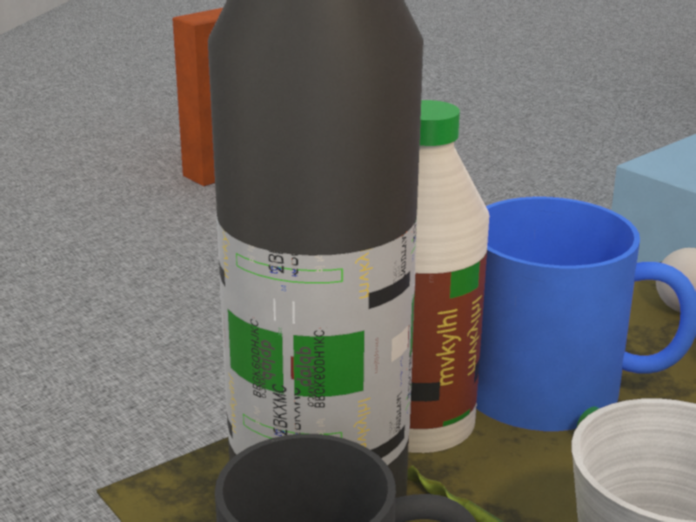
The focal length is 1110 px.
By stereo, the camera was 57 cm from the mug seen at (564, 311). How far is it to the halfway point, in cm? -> 28.5 centimeters
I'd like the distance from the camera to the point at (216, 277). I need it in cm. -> 260.4 centimeters
